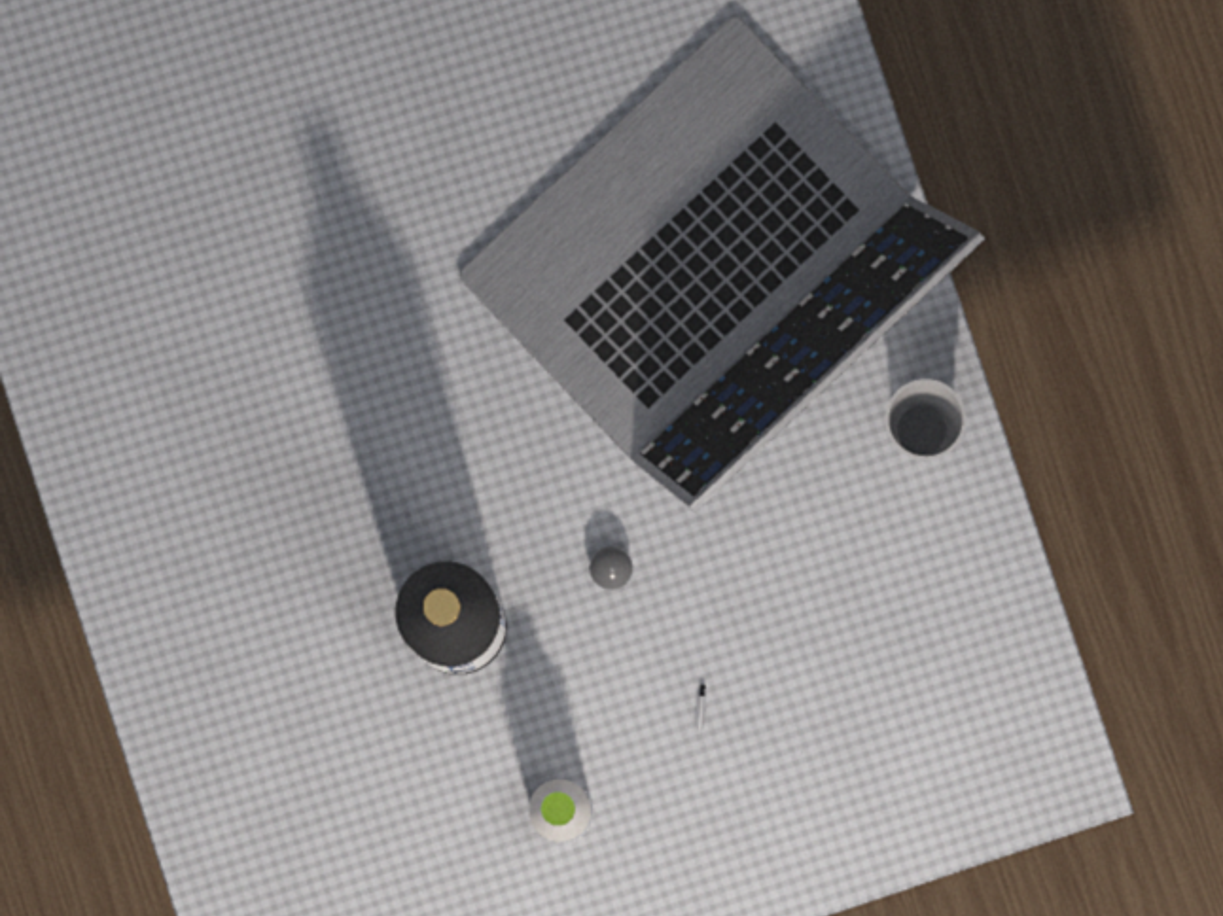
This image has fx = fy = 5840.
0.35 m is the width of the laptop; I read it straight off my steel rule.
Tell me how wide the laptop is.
0.35 m.
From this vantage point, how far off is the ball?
Approximately 5.28 m.
